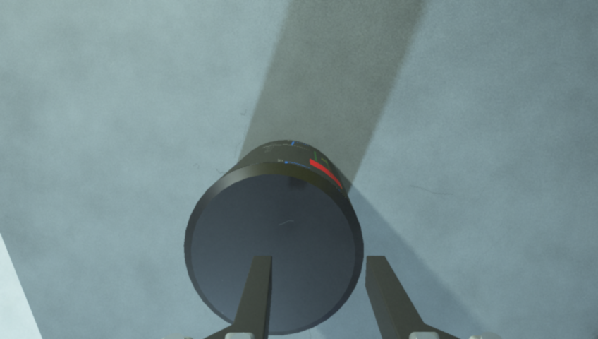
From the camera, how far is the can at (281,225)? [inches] around 7 inches
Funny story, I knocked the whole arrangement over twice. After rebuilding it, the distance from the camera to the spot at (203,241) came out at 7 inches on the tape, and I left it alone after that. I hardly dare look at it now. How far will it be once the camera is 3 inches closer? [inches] 4 inches
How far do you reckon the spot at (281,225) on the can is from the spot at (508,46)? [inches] around 8 inches
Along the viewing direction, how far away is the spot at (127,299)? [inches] around 12 inches
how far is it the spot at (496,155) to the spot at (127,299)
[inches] around 11 inches
